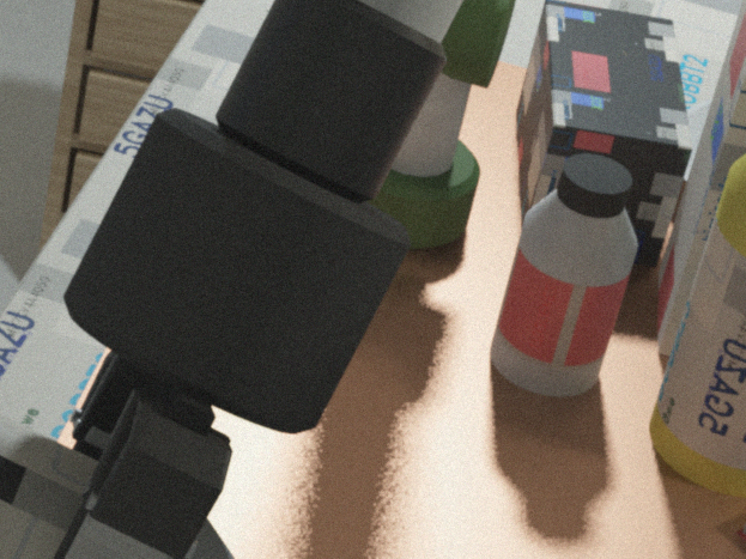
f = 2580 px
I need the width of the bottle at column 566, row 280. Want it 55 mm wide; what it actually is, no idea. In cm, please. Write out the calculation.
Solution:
Depth ~ 112.0 cm
Endpoints: (514, 259), (624, 290)
Apparent size = sqrt((624 - 514)**2 + (290 - 259)**2) = 114 px
Physical size = depth * apparent size / focal length = 112.0 * 114 / 2580 = 4.9 cm
